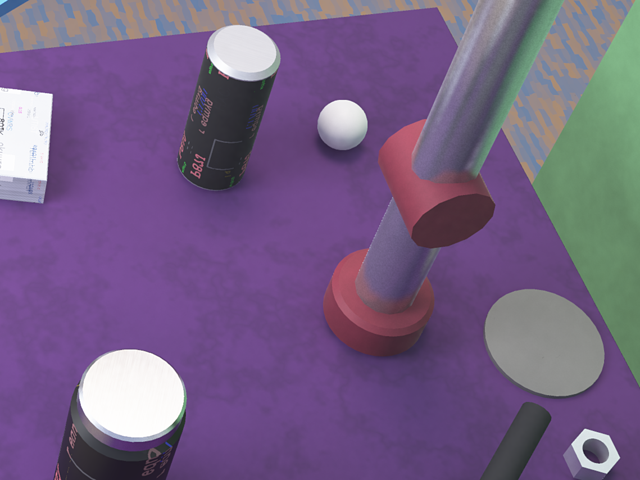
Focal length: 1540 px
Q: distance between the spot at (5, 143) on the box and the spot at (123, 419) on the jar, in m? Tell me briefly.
Estimated: 0.32 m.
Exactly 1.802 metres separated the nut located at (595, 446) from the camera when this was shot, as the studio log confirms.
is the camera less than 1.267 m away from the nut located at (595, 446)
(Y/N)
N
